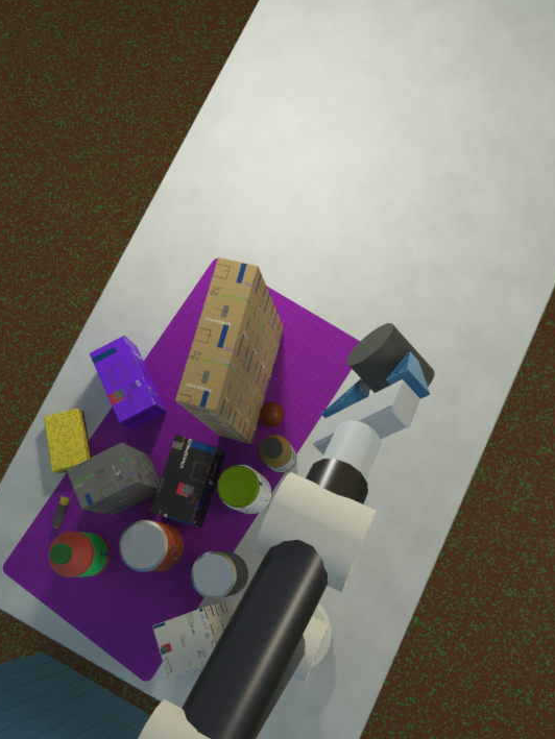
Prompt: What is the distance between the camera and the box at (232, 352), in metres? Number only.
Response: 1.078

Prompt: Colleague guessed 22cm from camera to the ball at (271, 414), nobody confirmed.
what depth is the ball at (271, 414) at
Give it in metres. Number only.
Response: 1.331

